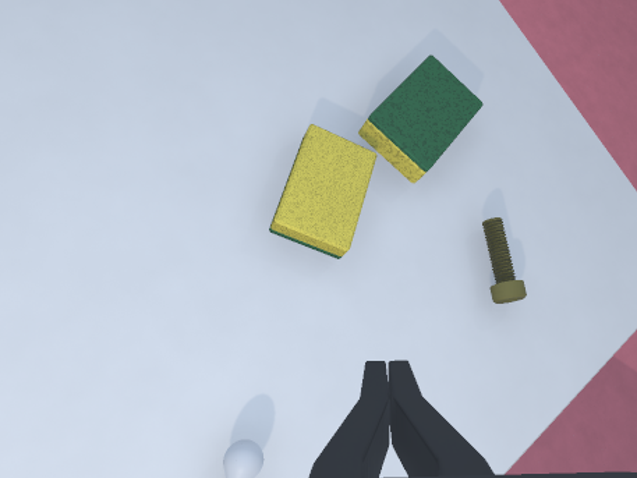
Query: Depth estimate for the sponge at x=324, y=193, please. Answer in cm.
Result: 43.5 cm
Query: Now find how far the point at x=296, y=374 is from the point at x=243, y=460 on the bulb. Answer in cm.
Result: 7.7 cm
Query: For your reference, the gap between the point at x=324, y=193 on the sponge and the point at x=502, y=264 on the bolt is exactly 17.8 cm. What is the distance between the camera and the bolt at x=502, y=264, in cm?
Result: 46.7 cm
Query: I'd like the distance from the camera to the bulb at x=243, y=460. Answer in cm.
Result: 34.8 cm
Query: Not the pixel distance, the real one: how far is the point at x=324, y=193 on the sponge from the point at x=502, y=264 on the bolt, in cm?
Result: 17.8 cm
